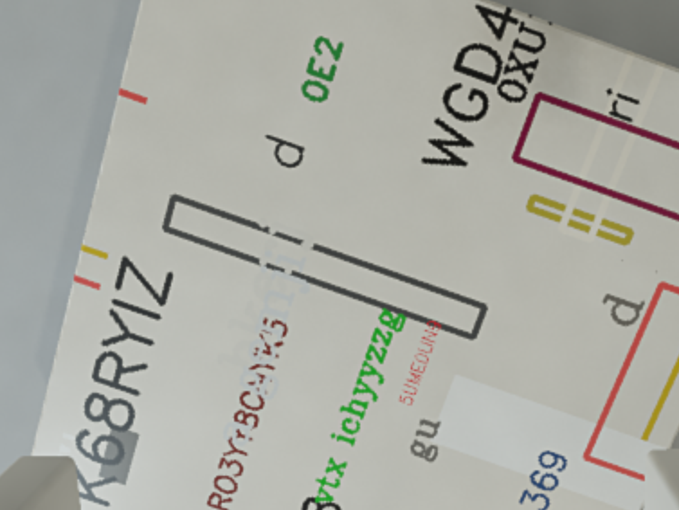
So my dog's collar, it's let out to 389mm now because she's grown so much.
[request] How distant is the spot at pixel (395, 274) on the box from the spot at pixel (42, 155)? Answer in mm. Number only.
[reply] 103
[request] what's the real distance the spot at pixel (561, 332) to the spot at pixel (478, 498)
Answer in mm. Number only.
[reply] 45
